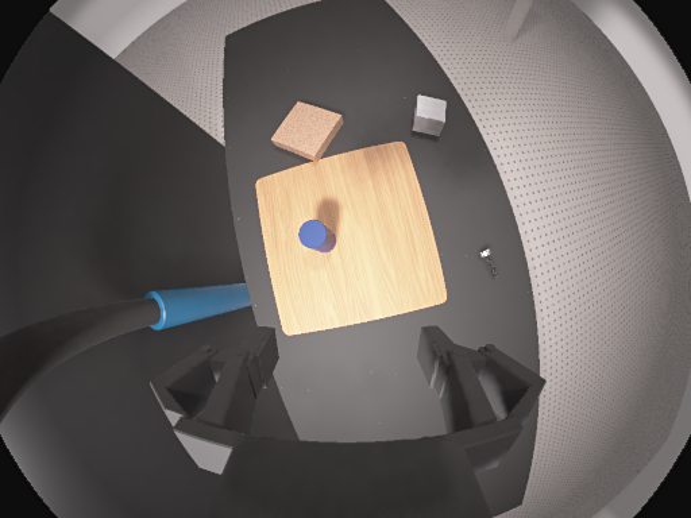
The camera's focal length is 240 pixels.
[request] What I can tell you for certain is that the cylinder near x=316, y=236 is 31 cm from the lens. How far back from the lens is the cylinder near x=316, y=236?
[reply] The cylinder near x=316, y=236 has a depth from the camera of 31 cm.
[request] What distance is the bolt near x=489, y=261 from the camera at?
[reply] The bolt near x=489, y=261 is at a depth of 34.9 cm.
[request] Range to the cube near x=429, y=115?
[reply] Relative to the camera, the cube near x=429, y=115 sits at a depth of 33.2 cm.
